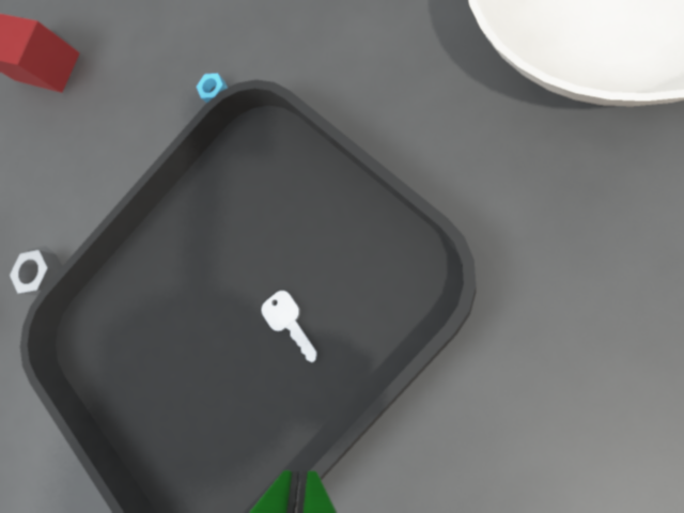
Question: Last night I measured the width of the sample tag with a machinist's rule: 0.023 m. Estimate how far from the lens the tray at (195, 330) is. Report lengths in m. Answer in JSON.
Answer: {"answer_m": 0.272}

